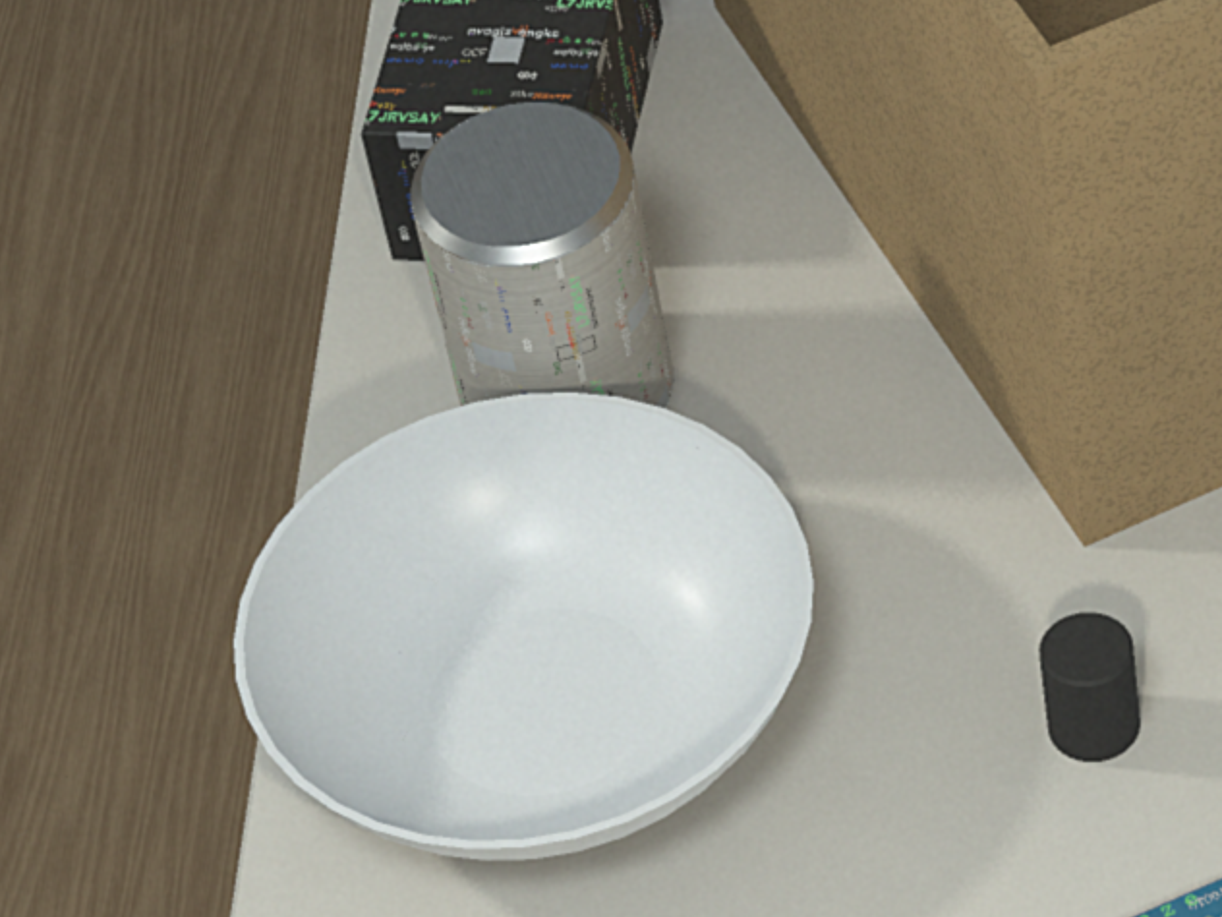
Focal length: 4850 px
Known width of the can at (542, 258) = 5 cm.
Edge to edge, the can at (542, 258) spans 5 cm.
